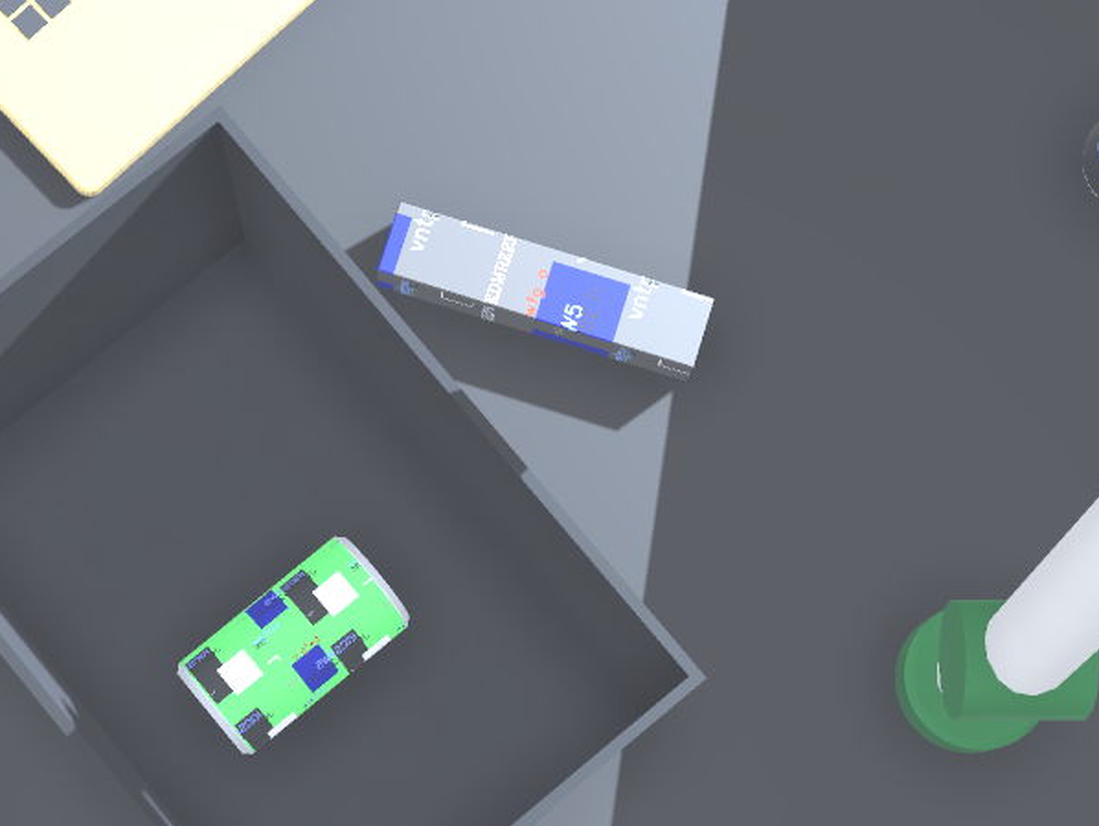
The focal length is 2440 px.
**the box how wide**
0.05 m

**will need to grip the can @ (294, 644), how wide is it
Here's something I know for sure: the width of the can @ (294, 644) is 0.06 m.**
0.06 m

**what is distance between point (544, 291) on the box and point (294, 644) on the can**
0.24 m

